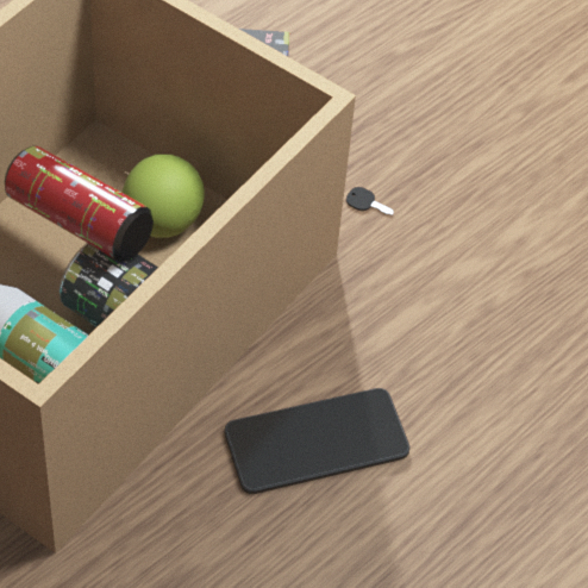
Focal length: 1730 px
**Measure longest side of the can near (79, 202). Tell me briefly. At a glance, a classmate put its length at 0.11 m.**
Estimated 0.14 m.

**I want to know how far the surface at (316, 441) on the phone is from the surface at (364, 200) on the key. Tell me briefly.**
Somewhere around 0.28 m.

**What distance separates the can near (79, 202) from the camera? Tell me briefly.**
Its depth is about 1.49 m.

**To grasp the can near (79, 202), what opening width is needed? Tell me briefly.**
0.05 m, roughly.

